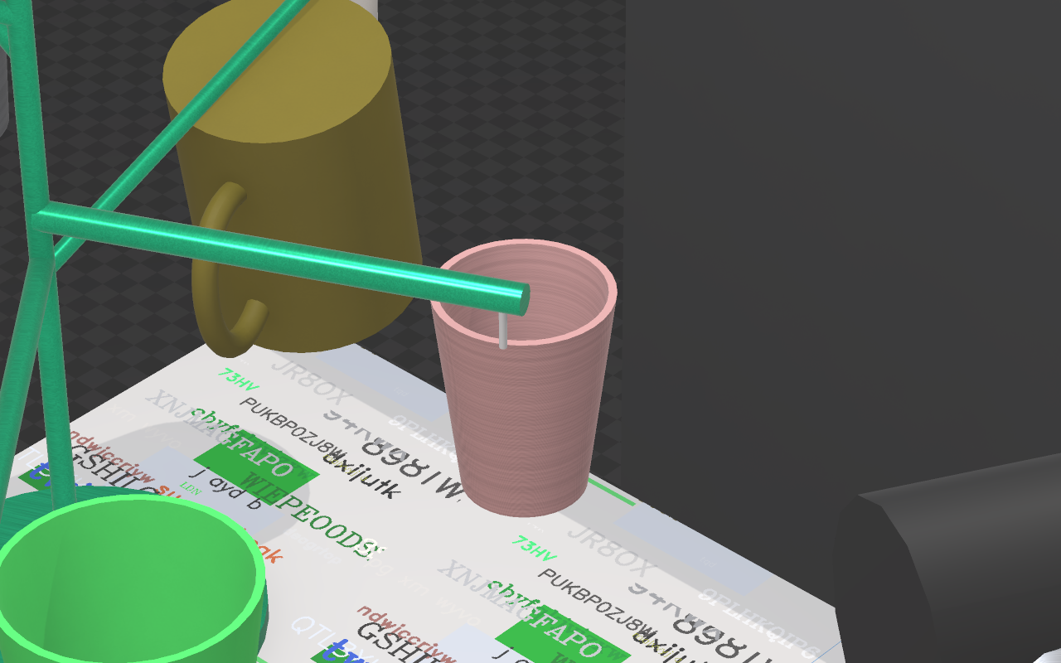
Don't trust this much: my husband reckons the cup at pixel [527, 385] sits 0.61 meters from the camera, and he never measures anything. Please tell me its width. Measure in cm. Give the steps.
Distance from the camera ≈ 138.2 cm
Opposite edges: (441, 365), (602, 390)
Span in pixels = √((602 - 441)² + (390 - 365)²) = 163 px
Focal length ≈ 3930 px
True span = distance from the camera × span in pixels / focal length = 138.2 × 163 / 3930 = 5.7 cm
